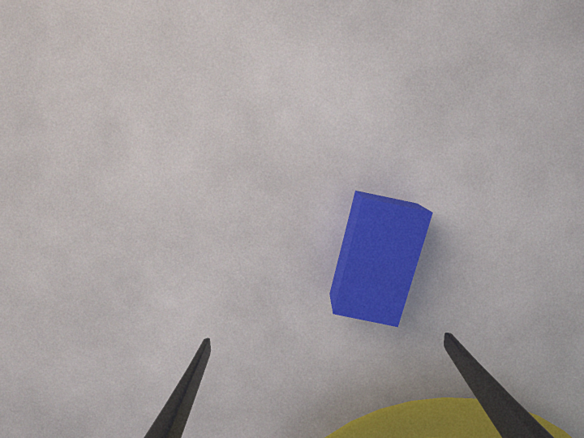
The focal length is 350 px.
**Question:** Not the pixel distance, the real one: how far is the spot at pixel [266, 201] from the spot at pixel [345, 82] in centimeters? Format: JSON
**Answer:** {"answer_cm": 7.3}

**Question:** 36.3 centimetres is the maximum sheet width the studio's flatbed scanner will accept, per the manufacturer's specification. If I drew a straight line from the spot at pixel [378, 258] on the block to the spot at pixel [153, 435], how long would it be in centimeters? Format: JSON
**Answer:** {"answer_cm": 12}

